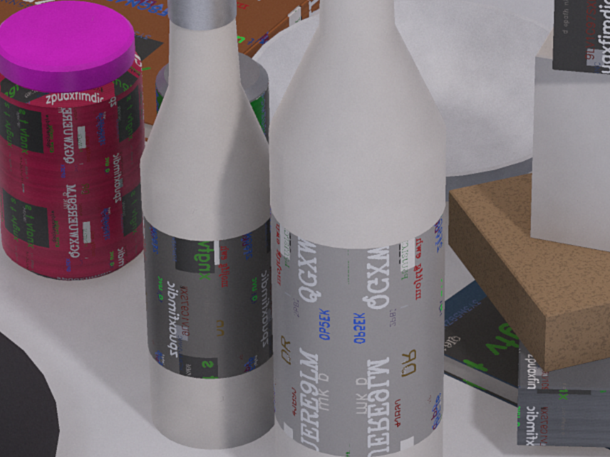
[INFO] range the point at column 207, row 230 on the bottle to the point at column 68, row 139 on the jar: 0.16 m.
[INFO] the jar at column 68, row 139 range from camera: 1.72 m.
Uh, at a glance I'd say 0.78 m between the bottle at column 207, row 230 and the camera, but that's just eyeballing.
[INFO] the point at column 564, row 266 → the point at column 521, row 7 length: 0.39 m.
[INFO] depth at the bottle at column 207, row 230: 1.59 m.
